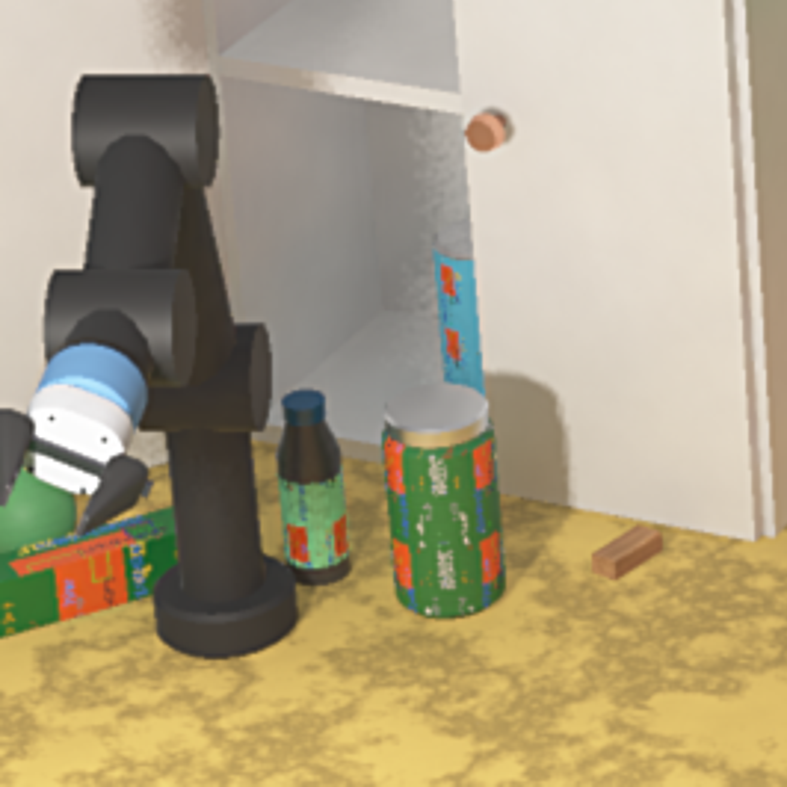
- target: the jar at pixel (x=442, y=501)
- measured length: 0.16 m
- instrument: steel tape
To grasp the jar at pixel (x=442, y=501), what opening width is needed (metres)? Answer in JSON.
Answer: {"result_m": 0.07}
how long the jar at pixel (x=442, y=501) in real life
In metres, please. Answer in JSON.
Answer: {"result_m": 0.16}
